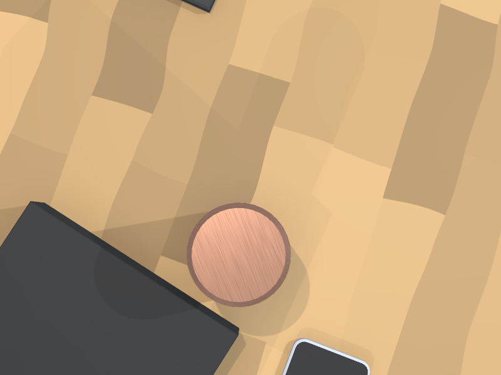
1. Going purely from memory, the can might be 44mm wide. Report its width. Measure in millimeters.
73 mm
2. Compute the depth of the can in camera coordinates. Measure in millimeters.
480 mm
